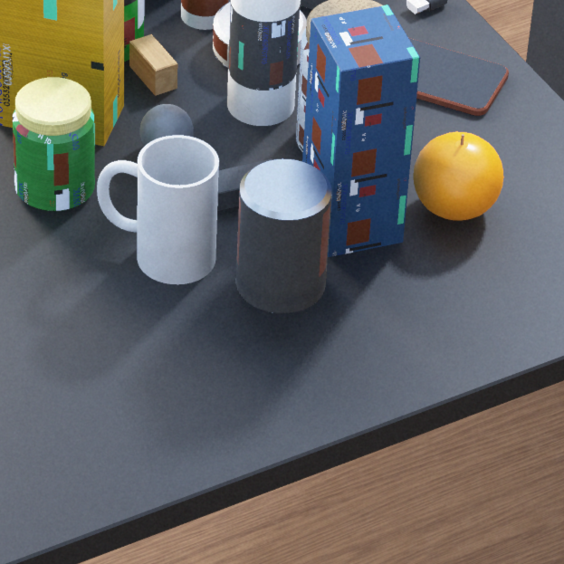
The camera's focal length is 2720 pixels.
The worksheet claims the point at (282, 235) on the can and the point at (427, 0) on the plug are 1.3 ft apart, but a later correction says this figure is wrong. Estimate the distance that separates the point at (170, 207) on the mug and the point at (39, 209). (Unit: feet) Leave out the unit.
0.5
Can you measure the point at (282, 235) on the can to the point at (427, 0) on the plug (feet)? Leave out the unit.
1.5
